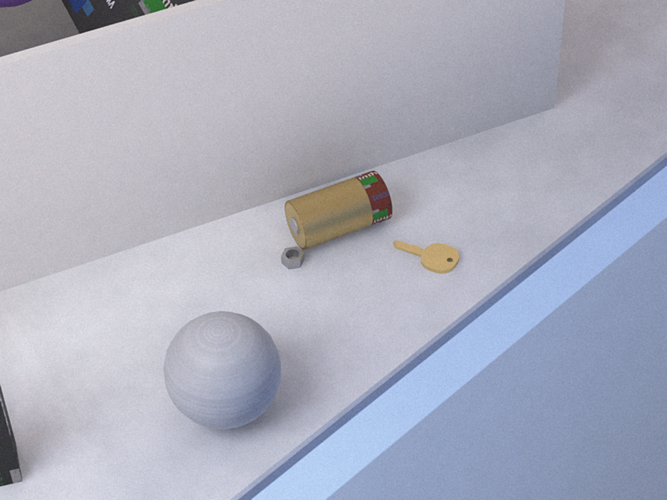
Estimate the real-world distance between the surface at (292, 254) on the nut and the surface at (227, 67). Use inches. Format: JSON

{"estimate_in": 5.1}

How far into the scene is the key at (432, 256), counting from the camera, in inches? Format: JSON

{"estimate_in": 40.2}

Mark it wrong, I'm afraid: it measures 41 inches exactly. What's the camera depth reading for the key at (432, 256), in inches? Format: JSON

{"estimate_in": 41}

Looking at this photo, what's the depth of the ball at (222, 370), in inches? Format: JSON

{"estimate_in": 35.6}

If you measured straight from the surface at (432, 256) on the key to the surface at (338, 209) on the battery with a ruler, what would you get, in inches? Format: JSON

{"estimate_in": 2.7}

